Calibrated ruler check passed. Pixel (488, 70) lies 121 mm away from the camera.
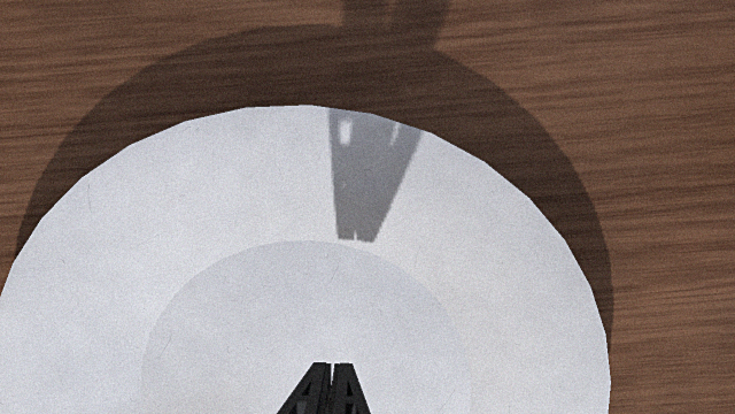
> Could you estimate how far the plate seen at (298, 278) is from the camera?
130 mm.
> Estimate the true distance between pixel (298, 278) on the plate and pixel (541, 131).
Straight line: 77 mm.
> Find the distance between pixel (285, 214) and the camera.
That's 123 mm.
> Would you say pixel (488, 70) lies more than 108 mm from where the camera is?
yes
